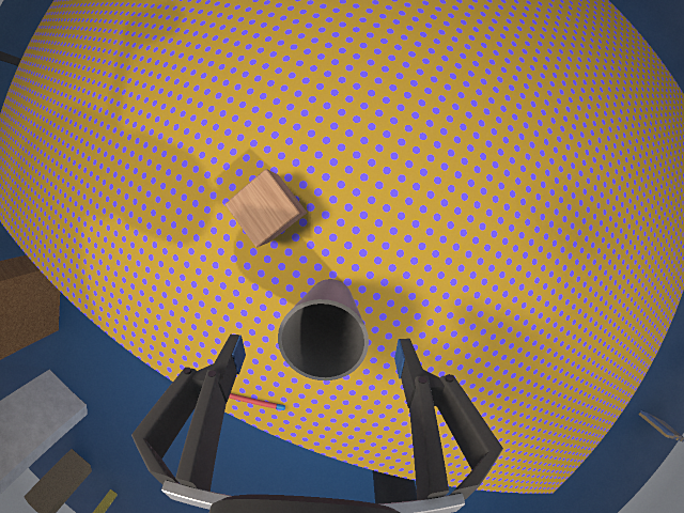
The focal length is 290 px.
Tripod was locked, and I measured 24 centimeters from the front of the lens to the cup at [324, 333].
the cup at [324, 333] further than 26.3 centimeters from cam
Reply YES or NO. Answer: NO
